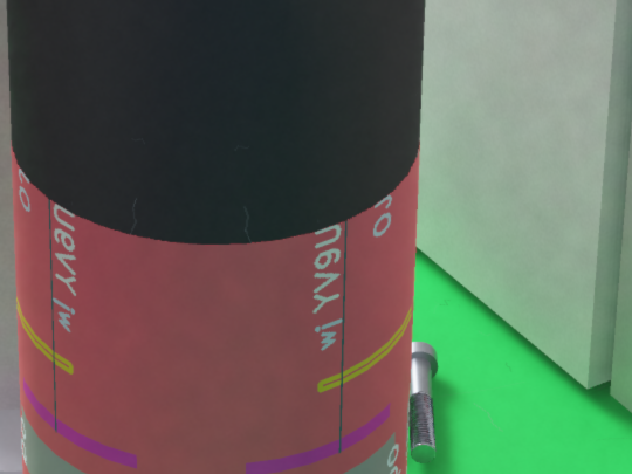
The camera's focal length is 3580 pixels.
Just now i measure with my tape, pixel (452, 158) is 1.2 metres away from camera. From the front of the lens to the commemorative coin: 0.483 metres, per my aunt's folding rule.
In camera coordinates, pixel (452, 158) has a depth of 1.2 metres.
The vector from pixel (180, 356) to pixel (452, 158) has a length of 0.32 metres.
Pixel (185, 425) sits 0.906 metres from the camera.
